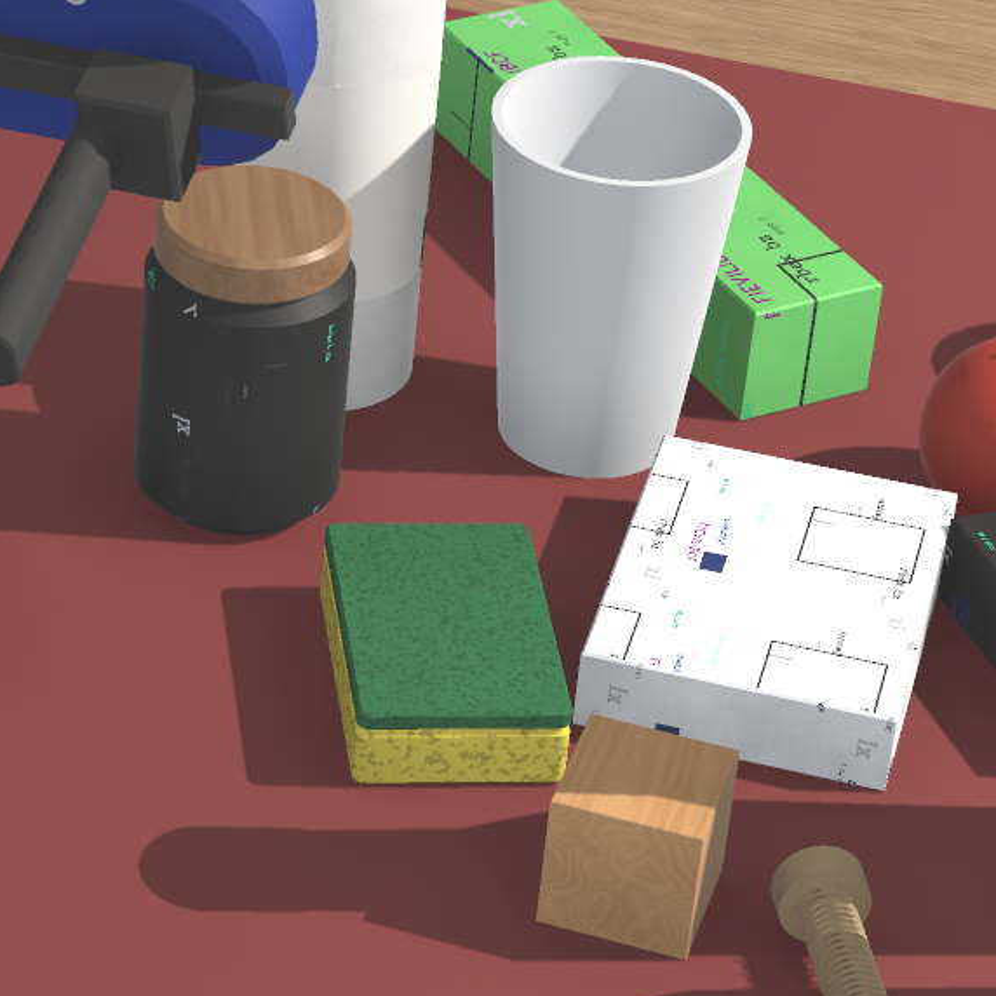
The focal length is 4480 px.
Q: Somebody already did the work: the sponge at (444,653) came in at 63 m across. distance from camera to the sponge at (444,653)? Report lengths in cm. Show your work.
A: 63 m can't be right, so I'll go by the picture.
Physical size ≈ 6.3 cm
Opposite edges: (331, 655), (557, 650)
Size in pixels = √((557 − 331)² + (655 − 650)²) = 226 px
Depth = focal length × physical size ÷ size in pixels = 4480 × 6.3 ÷ 226 = 124.9 cm
